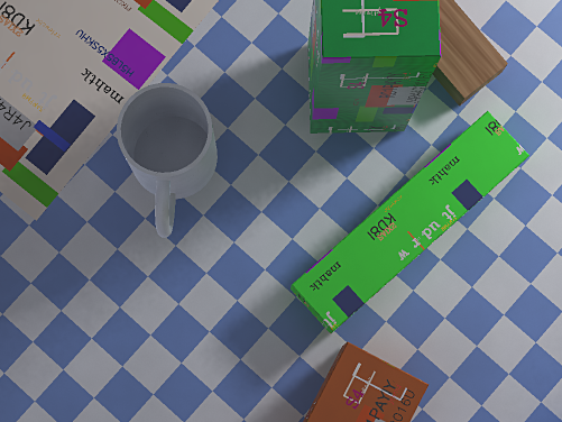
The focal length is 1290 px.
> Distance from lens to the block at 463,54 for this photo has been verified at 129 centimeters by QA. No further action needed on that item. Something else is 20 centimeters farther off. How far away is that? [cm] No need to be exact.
149 centimeters
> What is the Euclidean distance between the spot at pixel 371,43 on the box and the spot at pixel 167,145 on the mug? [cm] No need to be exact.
33 centimeters
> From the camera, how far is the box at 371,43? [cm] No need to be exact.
104 centimeters
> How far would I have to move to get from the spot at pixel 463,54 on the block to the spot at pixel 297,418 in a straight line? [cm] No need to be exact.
40 centimeters
